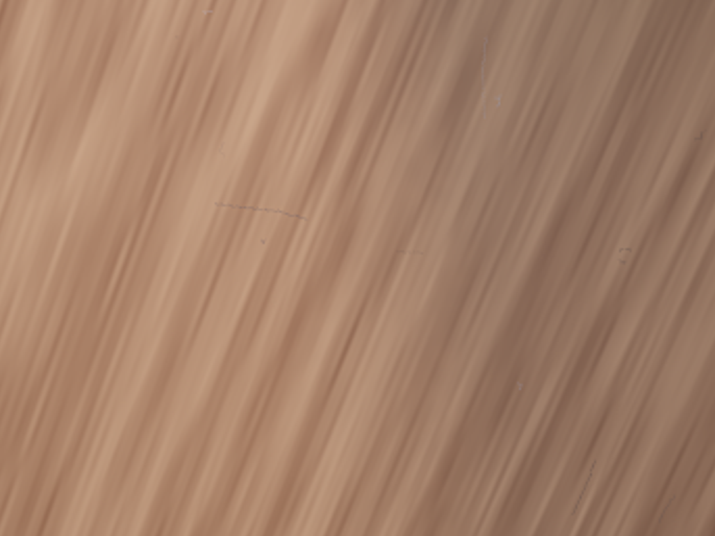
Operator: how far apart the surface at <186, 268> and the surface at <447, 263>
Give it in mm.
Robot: 50 mm
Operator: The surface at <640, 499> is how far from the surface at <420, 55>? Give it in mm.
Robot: 101 mm
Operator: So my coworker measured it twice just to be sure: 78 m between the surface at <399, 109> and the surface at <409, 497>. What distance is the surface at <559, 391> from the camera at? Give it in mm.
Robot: 198 mm
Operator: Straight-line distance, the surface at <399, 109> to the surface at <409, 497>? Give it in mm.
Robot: That 78 m doesn't fit this picture. I'd estimate 78 mm.
